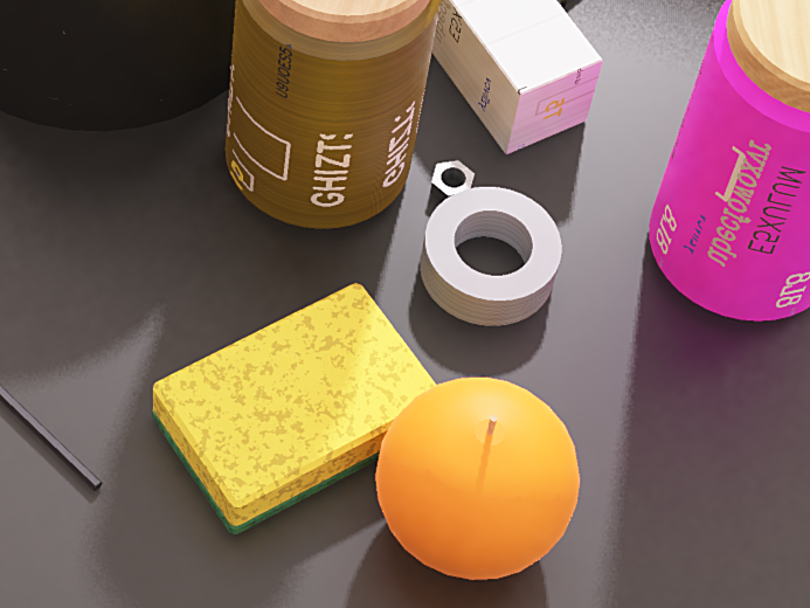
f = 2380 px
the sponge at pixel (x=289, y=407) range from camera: 90.9 centimeters.
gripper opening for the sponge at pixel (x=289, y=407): 6.5 centimeters.
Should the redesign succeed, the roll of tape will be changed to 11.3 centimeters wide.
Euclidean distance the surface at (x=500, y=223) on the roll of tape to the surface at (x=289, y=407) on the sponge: 13.3 centimeters.
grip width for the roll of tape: 5.4 centimeters.
